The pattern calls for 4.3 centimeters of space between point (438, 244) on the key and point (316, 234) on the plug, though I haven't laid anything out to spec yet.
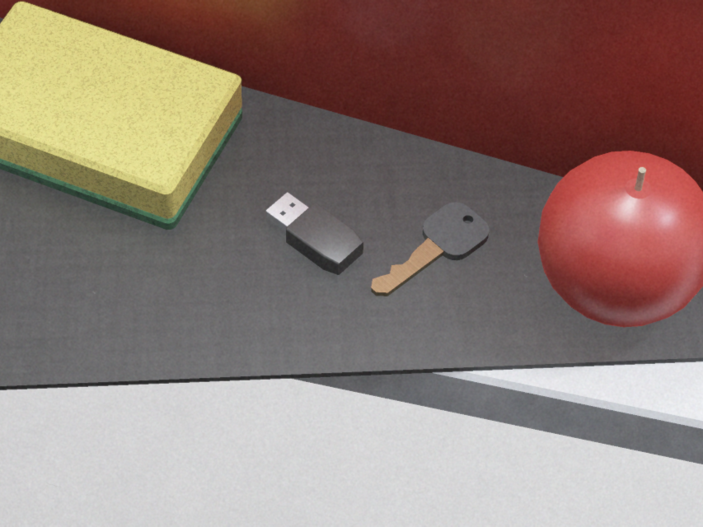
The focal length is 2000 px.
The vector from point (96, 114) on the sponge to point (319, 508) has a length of 93.9 centimeters.
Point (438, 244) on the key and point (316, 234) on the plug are 4.5 centimeters apart.
